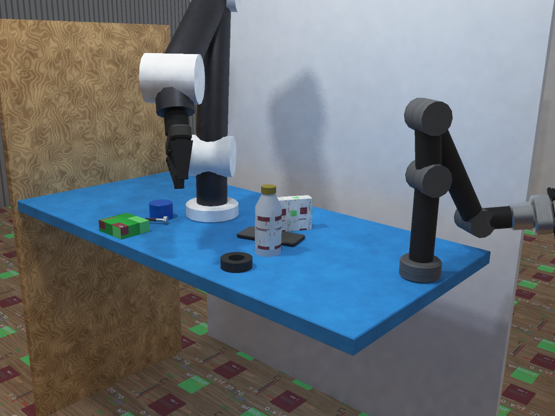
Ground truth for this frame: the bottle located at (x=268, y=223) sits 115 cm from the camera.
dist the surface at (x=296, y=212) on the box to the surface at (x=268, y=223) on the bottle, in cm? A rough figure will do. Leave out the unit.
18
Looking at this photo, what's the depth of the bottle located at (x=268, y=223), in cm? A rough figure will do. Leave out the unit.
115
